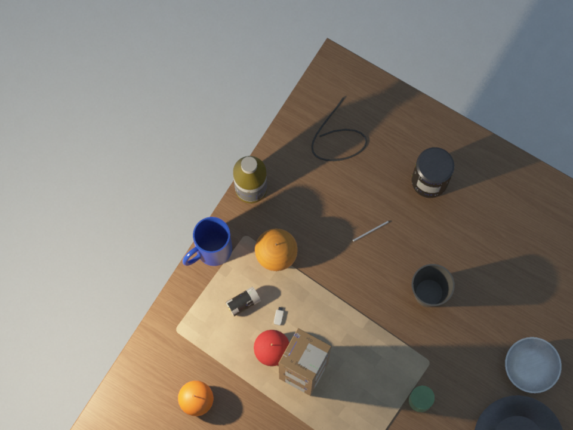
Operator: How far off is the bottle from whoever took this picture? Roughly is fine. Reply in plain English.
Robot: Looks like 2.5 m.
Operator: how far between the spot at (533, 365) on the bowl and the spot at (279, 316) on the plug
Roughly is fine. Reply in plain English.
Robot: Around 0.5 m, point to point.
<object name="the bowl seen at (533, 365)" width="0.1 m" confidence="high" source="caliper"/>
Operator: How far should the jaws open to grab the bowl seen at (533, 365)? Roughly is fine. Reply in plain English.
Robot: 0.1 m
